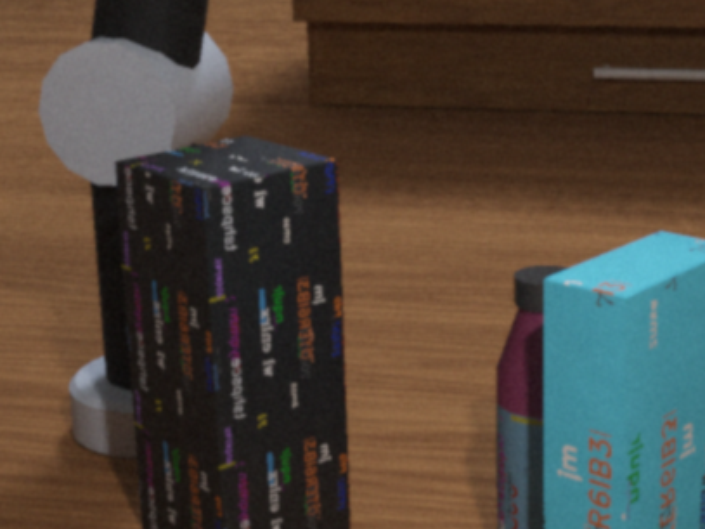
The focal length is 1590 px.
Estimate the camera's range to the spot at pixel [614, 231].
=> ~132.6 centimeters
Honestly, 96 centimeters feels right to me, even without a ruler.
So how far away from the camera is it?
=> ~132.6 centimeters
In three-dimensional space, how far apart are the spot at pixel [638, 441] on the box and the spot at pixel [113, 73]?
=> ~36.2 centimeters
